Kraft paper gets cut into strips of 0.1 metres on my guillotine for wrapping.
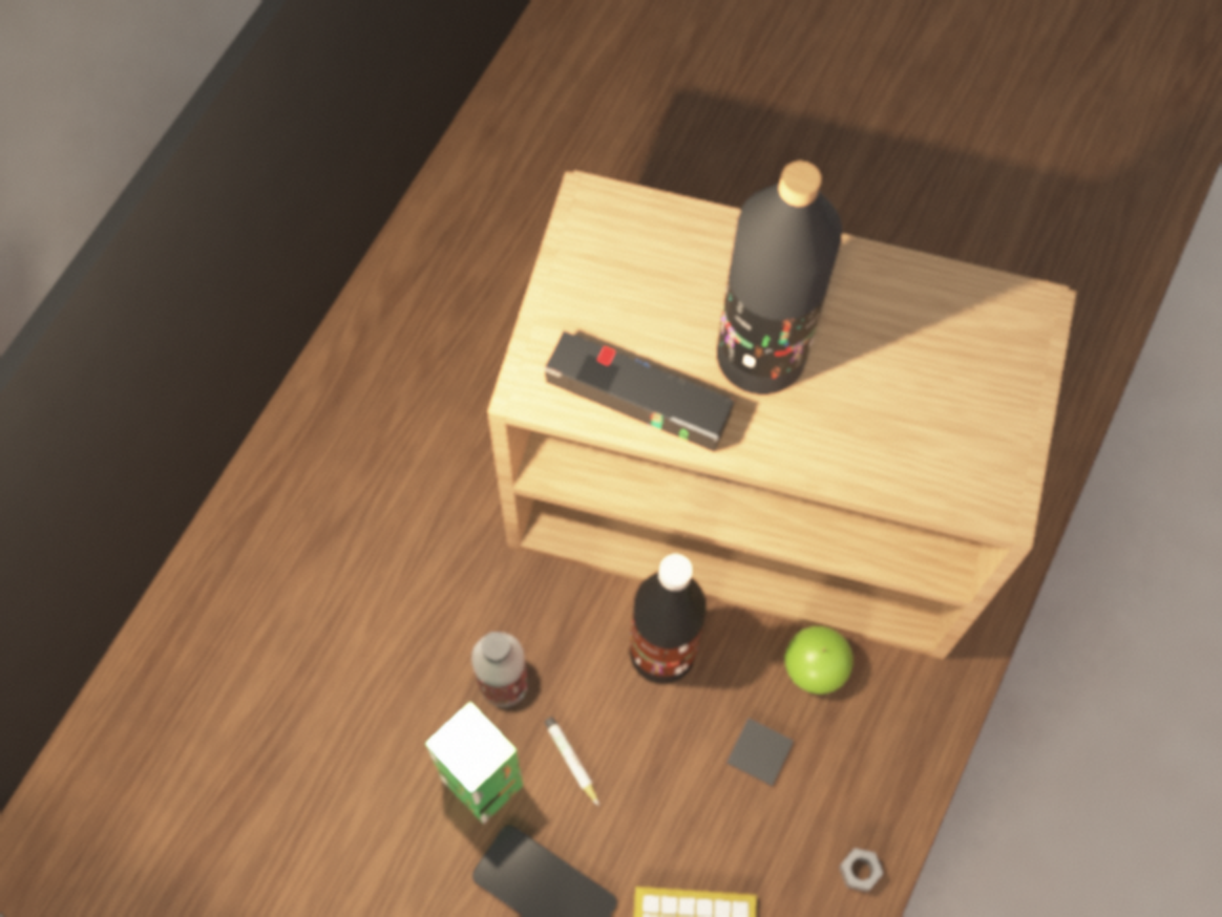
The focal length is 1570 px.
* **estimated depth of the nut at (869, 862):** 1.7 metres
